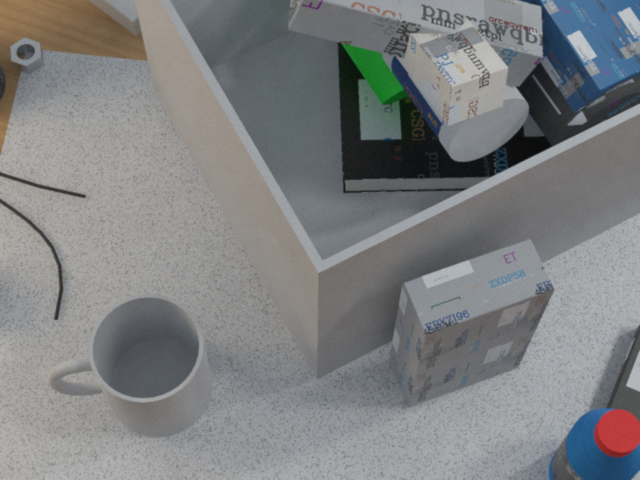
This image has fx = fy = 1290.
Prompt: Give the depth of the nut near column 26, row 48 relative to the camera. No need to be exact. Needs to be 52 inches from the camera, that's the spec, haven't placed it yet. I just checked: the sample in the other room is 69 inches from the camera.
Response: 45 inches

